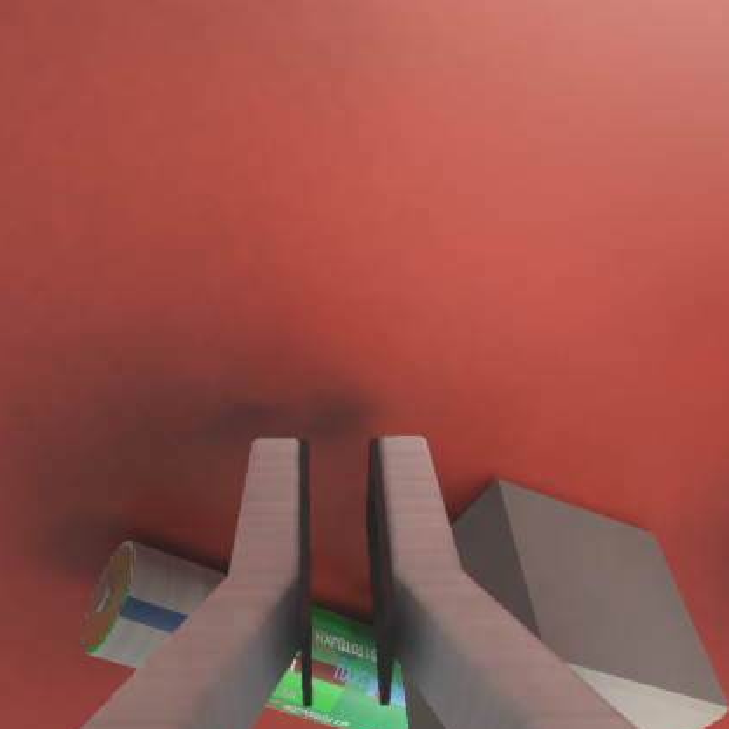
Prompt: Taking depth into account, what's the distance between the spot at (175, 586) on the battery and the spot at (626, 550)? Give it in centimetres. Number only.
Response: 8.3

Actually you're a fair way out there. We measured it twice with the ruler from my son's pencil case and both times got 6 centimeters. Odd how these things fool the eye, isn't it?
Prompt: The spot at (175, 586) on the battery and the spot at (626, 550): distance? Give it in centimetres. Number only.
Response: 6

